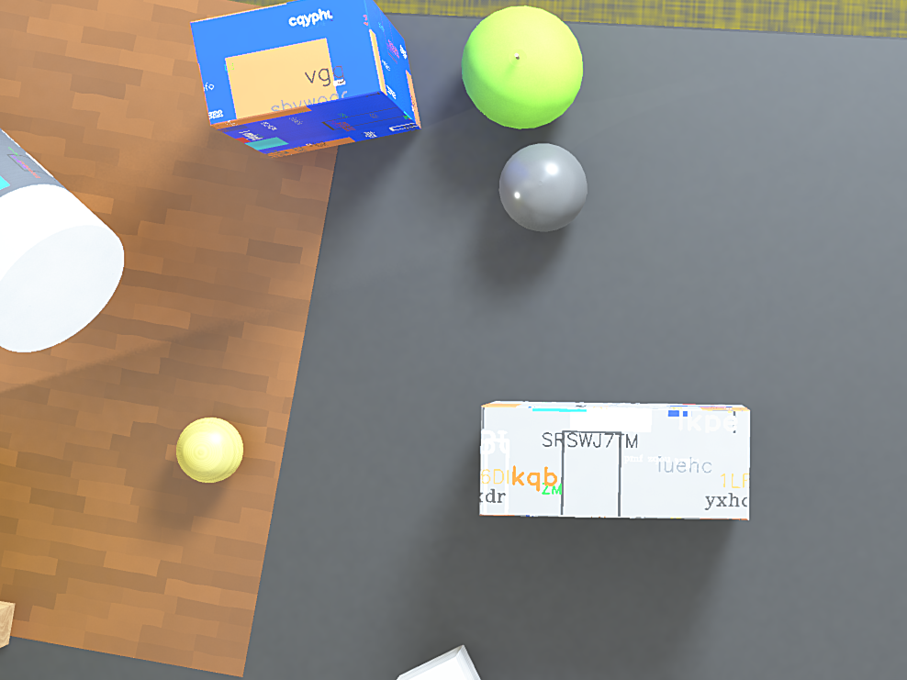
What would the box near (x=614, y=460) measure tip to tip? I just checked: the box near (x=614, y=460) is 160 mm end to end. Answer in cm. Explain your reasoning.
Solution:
Real span = 16.0 cm (from the question)
So the length is 16.0 cm.
